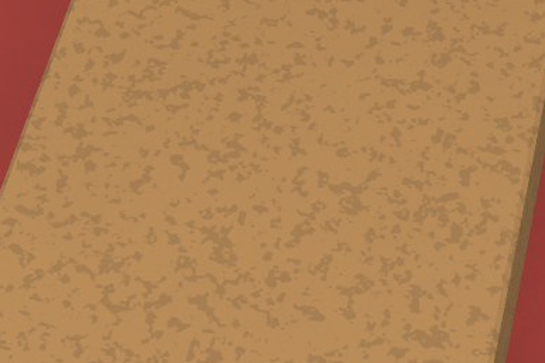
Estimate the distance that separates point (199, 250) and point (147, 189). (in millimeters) 13
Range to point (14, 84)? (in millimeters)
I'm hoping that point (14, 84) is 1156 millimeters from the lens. 403
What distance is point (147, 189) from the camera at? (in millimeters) 349
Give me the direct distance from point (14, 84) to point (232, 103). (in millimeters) 58
